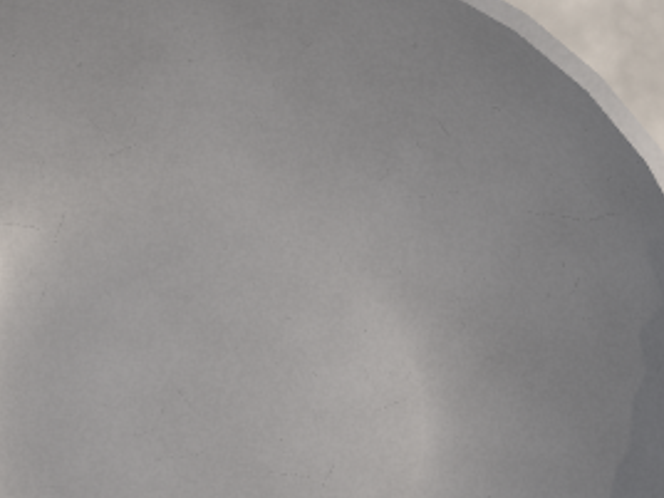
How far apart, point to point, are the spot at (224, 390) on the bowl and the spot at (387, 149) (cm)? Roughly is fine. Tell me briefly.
Just about 5cm.
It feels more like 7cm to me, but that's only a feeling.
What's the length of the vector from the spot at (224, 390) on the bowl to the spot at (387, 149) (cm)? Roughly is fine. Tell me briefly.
About 5cm apart.
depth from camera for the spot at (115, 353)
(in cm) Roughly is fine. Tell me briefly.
Roughly 22cm from the viewpoint.
